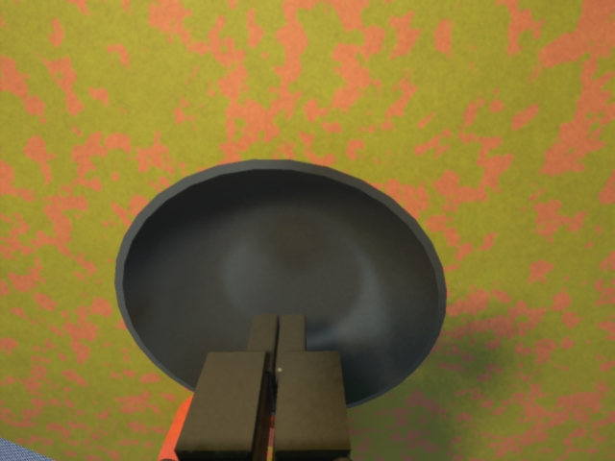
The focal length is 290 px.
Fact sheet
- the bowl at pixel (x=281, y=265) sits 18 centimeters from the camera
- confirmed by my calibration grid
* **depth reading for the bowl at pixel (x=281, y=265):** 18 centimeters
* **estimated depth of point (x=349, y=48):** 13.1 centimeters
